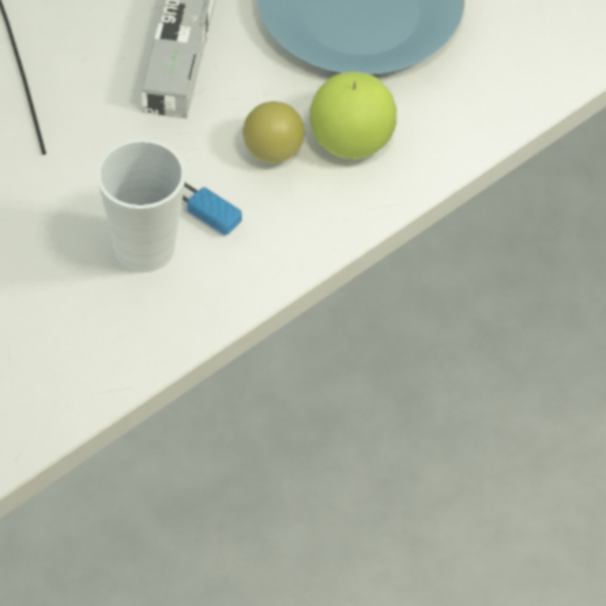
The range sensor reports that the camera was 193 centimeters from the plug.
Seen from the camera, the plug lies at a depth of 193 centimeters.
